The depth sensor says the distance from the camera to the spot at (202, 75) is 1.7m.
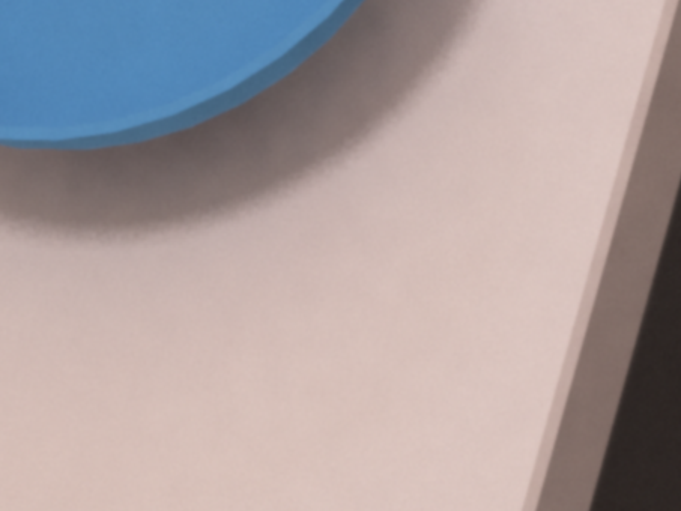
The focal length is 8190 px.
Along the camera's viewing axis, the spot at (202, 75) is 1.7m out.
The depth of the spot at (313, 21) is 1.66m.
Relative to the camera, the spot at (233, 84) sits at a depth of 1.66m.
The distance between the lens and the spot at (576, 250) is 1.65m.
